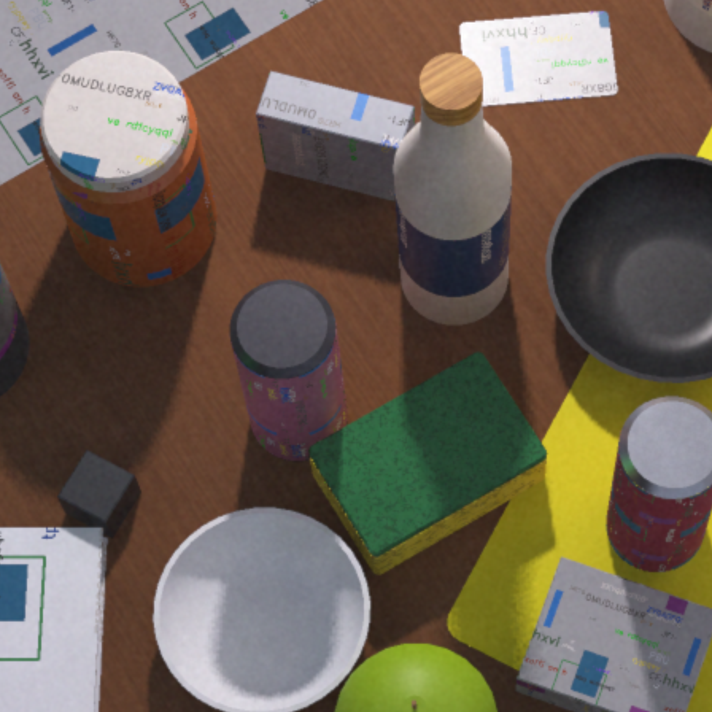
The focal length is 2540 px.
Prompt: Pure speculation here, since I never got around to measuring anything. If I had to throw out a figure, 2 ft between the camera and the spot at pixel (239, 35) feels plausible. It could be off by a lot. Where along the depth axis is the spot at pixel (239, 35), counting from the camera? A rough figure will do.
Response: 8 ft

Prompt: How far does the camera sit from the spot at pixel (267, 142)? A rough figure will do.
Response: 5 ft

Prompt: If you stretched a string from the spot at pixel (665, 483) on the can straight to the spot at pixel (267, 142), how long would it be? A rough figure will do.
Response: 1 ft

